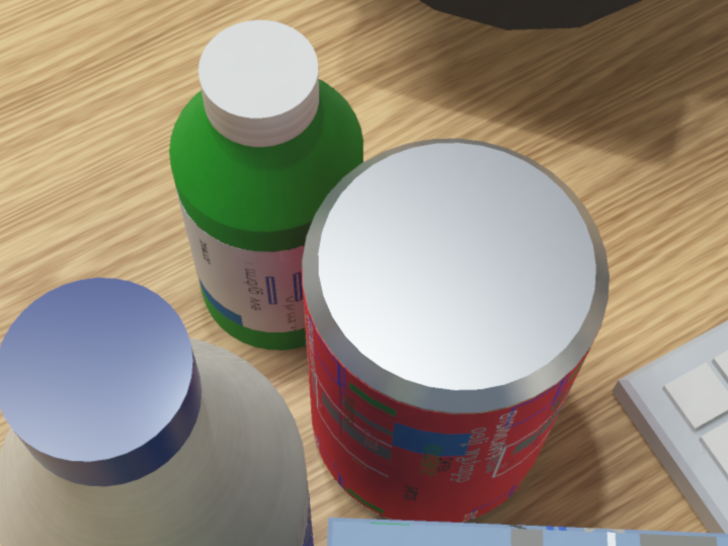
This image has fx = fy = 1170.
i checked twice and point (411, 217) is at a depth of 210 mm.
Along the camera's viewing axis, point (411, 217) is 210 mm out.
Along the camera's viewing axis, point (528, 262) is 206 mm out.
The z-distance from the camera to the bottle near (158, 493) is 142 mm.
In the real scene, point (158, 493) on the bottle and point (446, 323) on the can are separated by 73 mm, point to point.
